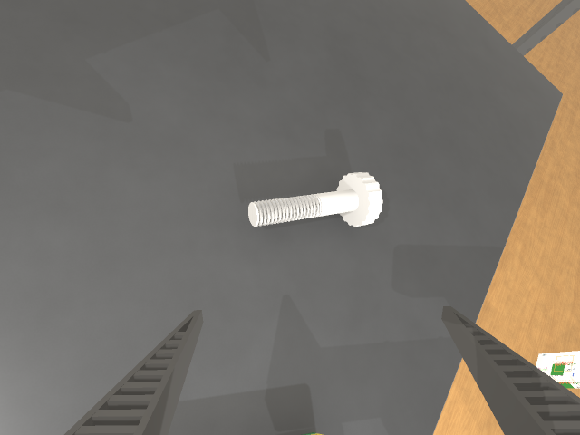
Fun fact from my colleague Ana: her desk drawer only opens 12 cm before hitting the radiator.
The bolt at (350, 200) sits 31 cm from the camera.
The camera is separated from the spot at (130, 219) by 26 cm.
